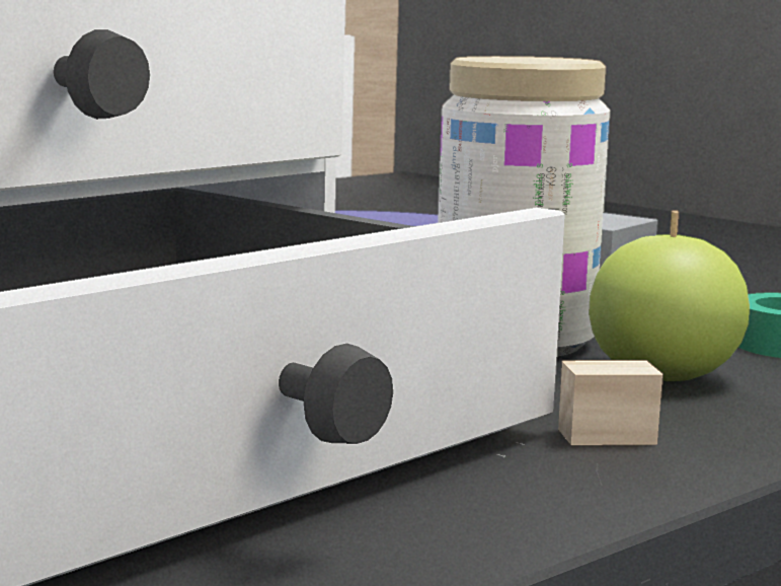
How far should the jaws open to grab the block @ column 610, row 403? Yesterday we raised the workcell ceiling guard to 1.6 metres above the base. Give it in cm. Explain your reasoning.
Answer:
Distance ≈ 49.0 cm
Edges: (560, 403), (659, 403)
Apparent size = 659 − 560 = 99 px
Focal length ≈ 1410 px
True size = distance × apparent size ÷ focal length = 49.0 × 99 ÷ 1410 = 3.4 cm
